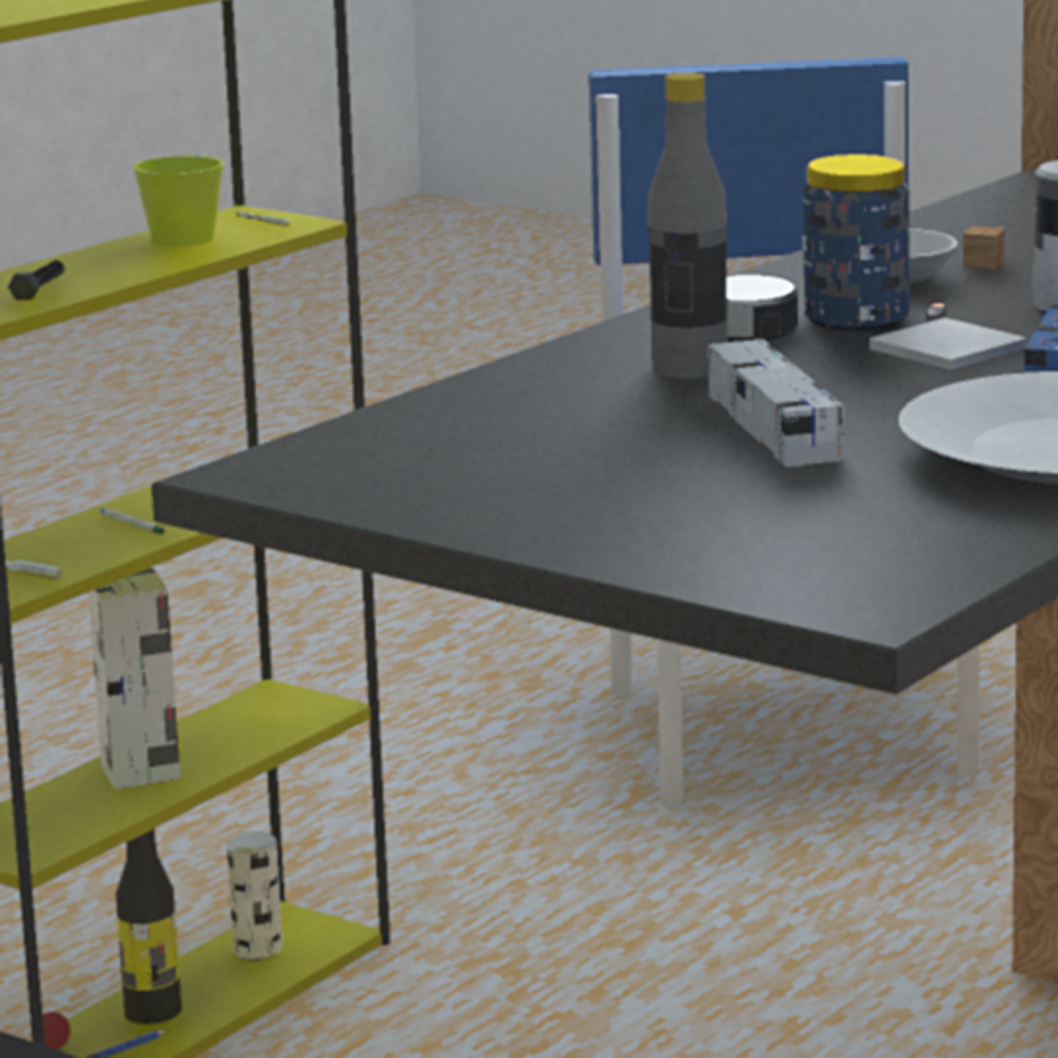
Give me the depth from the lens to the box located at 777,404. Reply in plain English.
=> The depth of the box located at 777,404 is 7.1ft.
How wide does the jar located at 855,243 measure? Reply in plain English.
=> In reality, the jar located at 855,243 is 0.3ft wide.
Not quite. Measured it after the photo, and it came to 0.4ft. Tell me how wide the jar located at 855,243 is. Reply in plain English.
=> The jar located at 855,243 measures 0.4ft across.
